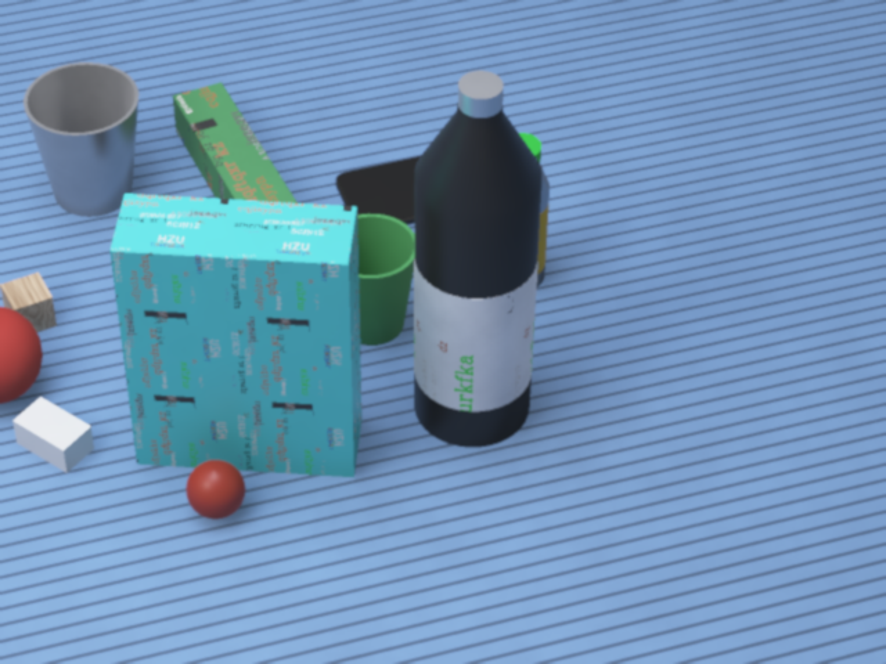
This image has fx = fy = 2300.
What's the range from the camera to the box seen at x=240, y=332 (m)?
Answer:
1.59 m, roughly.
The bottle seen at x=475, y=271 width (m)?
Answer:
0.09 m wide.
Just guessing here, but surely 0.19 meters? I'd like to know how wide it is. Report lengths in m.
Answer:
Approximately 0.09 m.
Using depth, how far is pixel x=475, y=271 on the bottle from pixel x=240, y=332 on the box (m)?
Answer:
Around 0.17 m, point to point.
